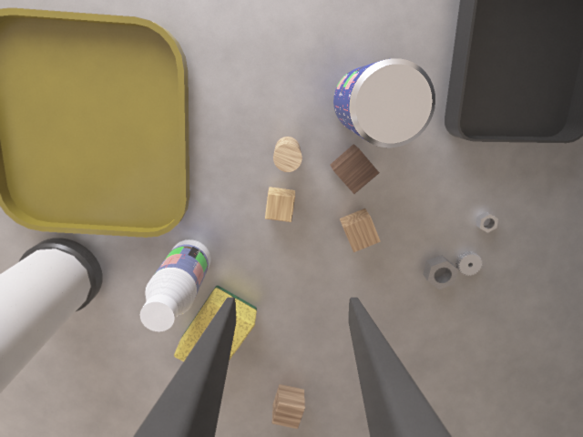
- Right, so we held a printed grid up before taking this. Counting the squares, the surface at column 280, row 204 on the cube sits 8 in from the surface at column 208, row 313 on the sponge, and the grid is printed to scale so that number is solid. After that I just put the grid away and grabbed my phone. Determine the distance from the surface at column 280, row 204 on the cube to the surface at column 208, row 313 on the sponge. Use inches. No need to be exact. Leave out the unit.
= 8
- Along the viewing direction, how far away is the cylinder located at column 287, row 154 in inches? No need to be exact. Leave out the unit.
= 20
